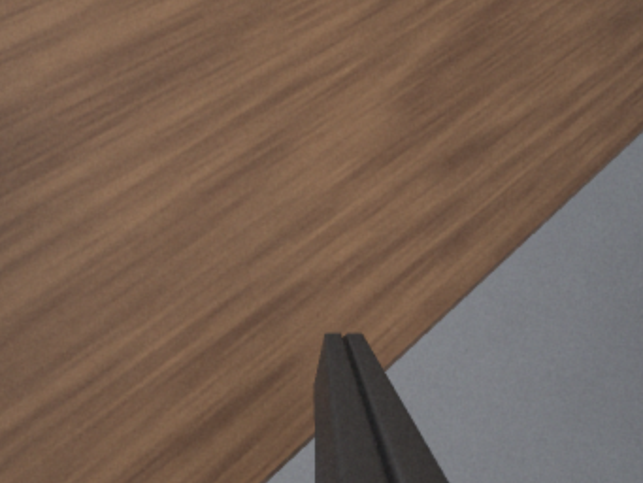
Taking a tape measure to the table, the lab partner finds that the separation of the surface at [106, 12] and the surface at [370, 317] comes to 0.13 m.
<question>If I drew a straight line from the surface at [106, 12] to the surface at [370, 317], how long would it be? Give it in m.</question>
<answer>0.13m</answer>
